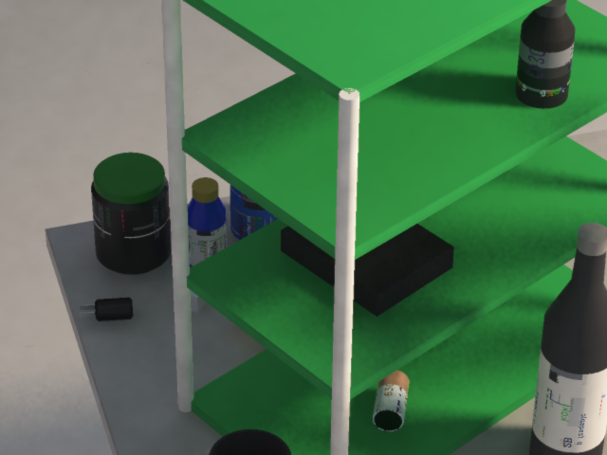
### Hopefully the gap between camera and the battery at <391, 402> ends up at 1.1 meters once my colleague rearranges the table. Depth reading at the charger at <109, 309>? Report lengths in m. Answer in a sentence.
The depth is 2.3 meters.

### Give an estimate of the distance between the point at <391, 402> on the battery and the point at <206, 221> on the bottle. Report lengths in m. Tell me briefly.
Looks like 0.32 meters.

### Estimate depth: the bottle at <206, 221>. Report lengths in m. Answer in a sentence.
It's about 2.31 meters away.

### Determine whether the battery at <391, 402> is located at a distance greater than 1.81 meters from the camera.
Yes.

